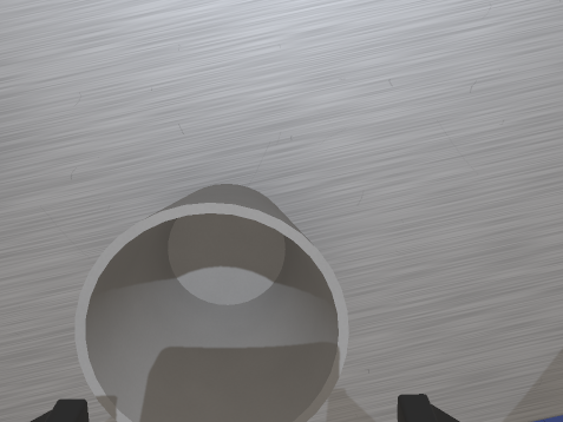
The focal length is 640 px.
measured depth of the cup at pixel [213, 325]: 25.6 centimeters
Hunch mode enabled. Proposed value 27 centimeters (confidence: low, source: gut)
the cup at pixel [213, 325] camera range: 25.6 centimeters
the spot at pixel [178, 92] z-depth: 25.5 centimeters
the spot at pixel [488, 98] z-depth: 26 centimeters
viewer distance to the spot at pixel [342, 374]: 28.6 centimeters
